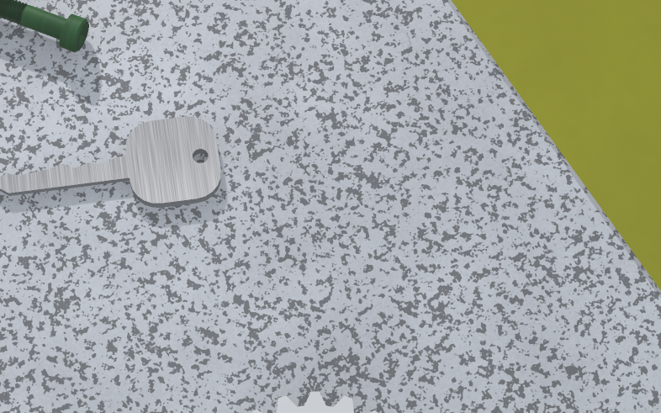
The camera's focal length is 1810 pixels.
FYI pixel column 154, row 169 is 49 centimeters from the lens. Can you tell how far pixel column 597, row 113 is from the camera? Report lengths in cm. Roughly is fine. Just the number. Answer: 128
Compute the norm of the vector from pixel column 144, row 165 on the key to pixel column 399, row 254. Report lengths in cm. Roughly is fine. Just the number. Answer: 7
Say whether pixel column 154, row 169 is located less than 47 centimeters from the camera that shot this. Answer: no
